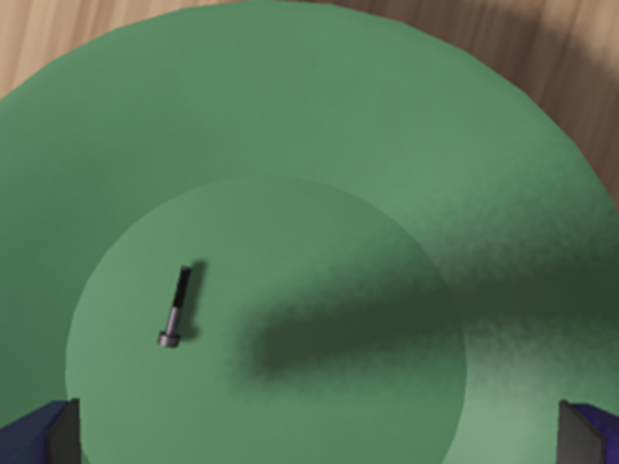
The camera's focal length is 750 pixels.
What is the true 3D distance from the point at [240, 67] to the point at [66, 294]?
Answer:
7.3 cm.
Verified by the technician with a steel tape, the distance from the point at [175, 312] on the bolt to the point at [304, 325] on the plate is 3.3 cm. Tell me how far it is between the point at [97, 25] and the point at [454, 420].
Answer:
13.6 cm.
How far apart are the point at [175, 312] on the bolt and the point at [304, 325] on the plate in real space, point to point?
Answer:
3.3 cm.
